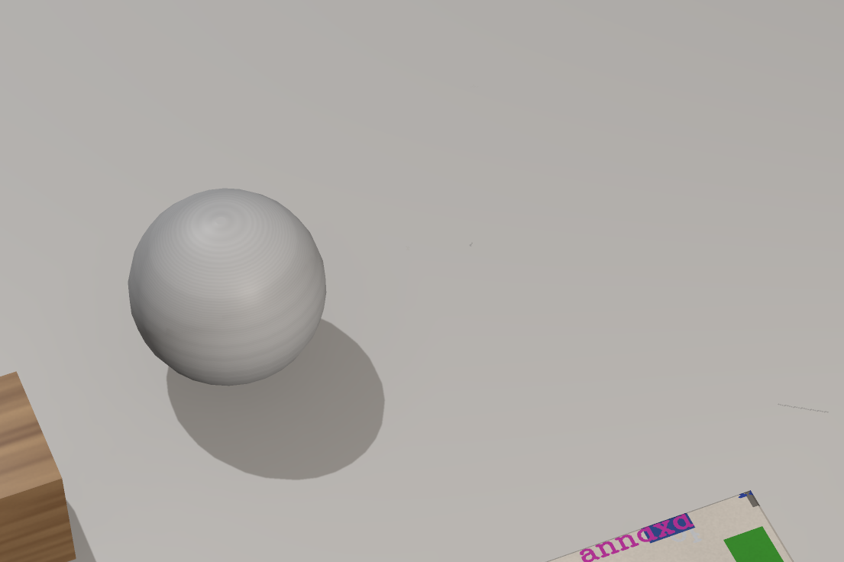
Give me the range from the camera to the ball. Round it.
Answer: 85 centimeters.
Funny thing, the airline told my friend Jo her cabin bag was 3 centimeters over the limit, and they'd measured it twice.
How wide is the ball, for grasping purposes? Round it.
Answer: 6 centimeters.
